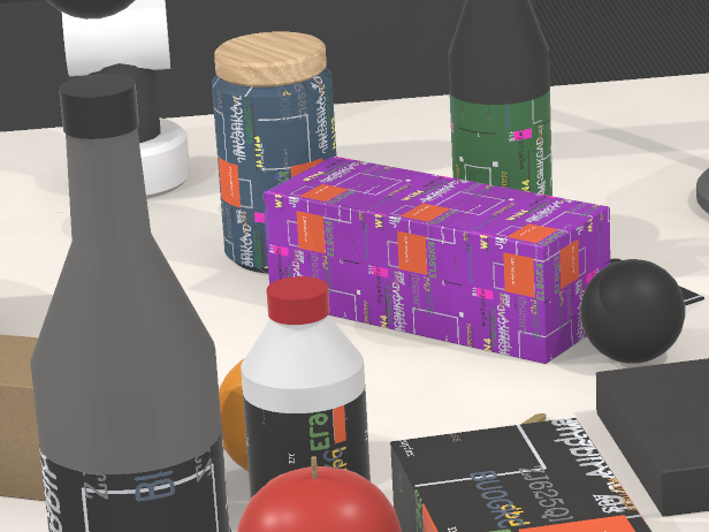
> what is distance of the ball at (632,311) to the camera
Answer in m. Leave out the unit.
1.49
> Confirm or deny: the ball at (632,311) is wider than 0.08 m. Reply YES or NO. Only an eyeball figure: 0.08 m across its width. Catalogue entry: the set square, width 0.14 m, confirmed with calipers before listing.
NO
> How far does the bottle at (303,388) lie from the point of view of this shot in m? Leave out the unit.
1.3
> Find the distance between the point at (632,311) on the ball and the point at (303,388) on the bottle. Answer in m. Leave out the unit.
0.27
